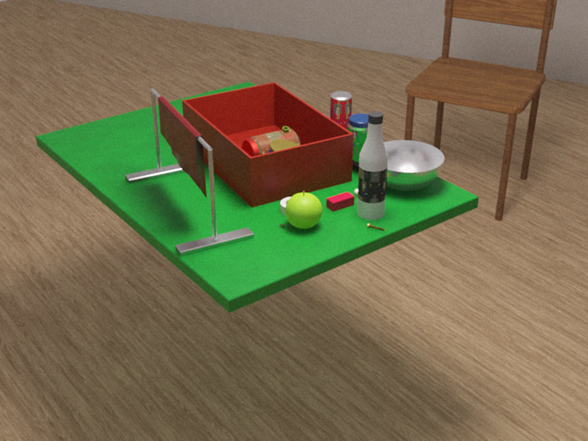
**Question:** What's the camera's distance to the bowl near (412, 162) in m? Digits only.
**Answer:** 1.98

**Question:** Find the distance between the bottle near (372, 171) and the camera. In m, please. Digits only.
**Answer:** 1.73

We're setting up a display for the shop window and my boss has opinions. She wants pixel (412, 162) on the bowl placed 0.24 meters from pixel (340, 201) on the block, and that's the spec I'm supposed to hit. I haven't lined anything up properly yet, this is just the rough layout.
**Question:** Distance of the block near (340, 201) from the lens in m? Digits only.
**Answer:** 1.82

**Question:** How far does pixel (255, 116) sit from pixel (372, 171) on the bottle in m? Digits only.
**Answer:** 0.55

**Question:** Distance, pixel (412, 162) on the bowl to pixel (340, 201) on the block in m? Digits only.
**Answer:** 0.26

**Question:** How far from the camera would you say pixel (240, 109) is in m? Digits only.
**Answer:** 2.15

